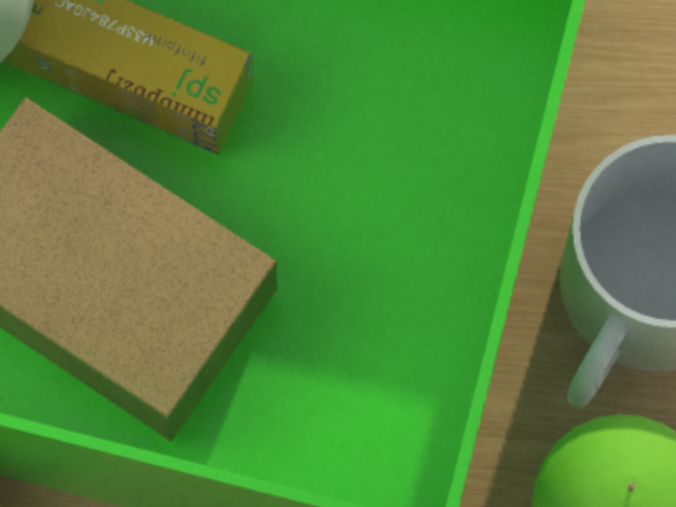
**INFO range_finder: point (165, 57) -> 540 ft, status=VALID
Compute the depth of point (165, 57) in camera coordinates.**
About 5.4 ft, going by the photo. Is 540 ft a typo?

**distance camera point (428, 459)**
It's about 5.4 ft away.

